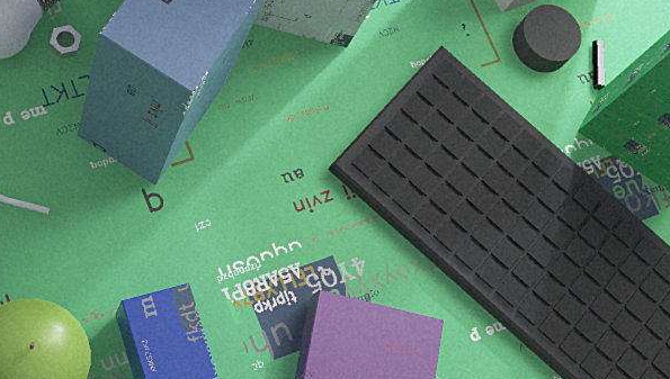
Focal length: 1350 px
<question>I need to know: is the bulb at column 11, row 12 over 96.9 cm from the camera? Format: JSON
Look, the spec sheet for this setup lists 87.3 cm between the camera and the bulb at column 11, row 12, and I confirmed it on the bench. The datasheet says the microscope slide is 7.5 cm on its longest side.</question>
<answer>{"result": false}</answer>
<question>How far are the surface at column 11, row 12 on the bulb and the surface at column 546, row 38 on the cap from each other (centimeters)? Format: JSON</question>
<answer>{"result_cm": 38.6}</answer>
